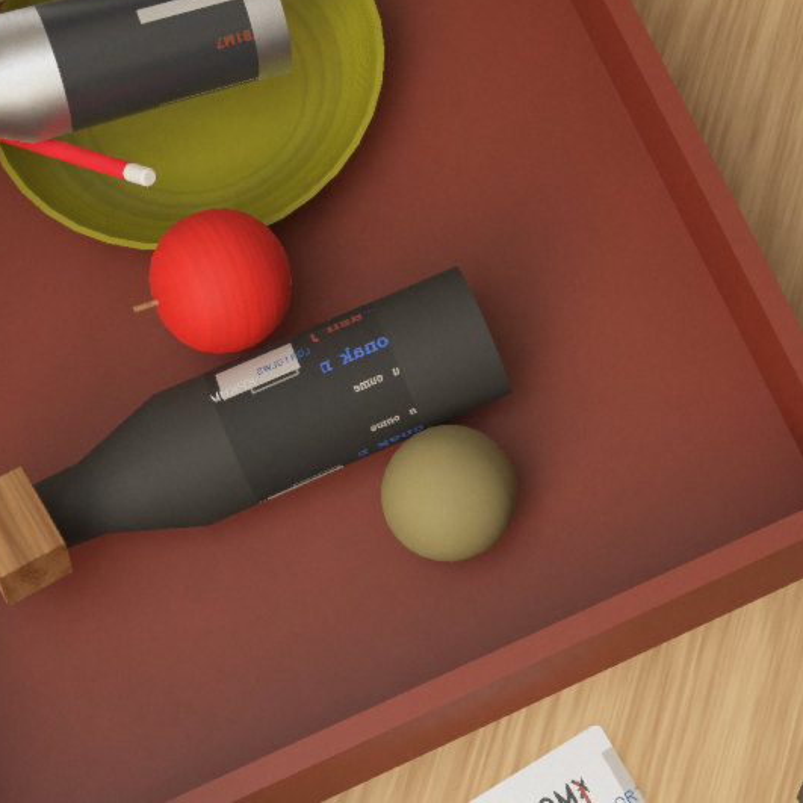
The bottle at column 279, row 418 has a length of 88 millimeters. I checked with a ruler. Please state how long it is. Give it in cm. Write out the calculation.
Real size = 8.8 cm (from the question)
There's nothing to calculate: the length is 8.8 cm.
